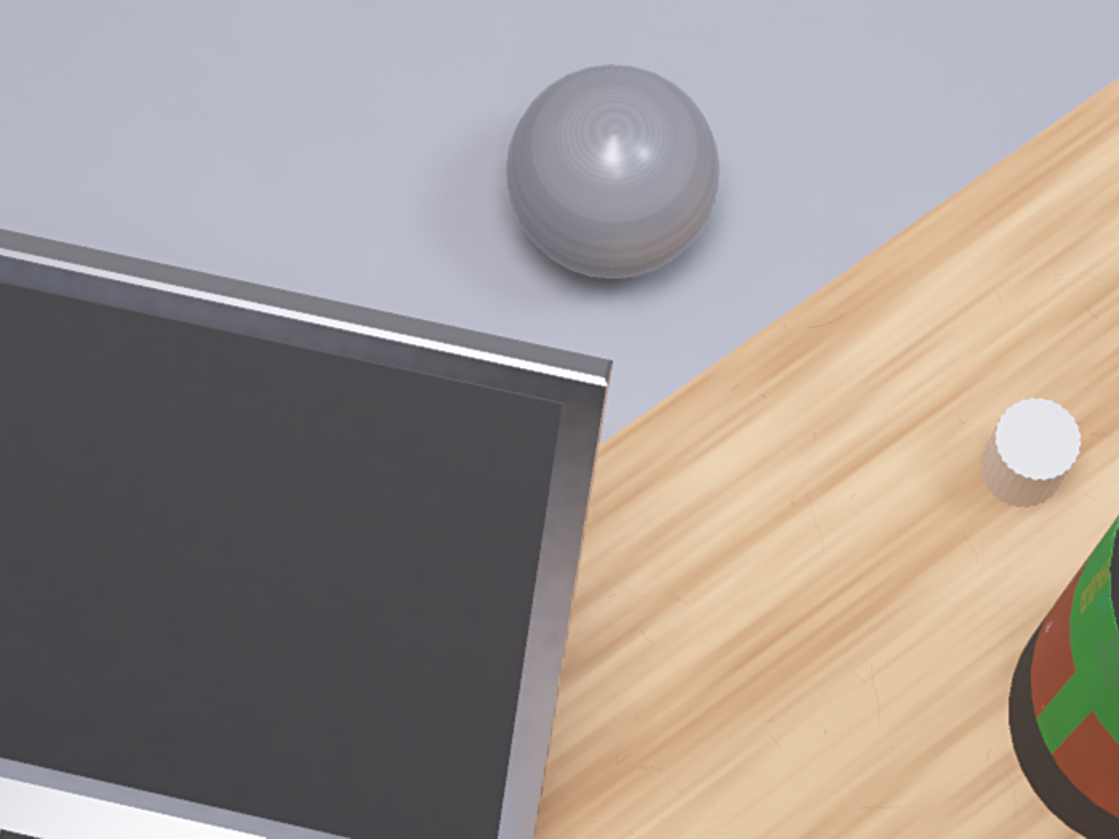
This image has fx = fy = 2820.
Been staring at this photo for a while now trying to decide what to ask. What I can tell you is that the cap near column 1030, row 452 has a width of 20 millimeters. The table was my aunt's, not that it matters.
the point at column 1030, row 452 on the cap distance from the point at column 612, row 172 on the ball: 120 millimeters.
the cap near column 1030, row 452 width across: 20 millimeters.
